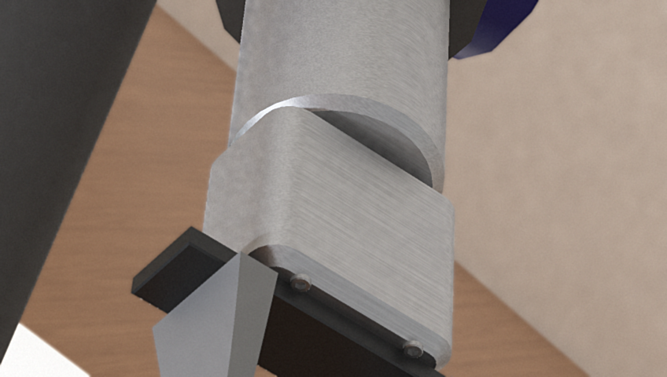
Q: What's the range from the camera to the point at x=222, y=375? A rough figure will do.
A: Depth: 53 centimetres.
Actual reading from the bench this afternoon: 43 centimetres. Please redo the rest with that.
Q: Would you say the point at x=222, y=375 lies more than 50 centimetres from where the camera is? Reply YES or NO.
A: NO
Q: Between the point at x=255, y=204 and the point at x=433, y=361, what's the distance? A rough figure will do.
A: 5 centimetres
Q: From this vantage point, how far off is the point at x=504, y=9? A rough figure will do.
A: The camera is 57 centimetres from the point at x=504, y=9.
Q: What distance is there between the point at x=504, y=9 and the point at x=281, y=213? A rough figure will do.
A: Straight line: 13 centimetres.
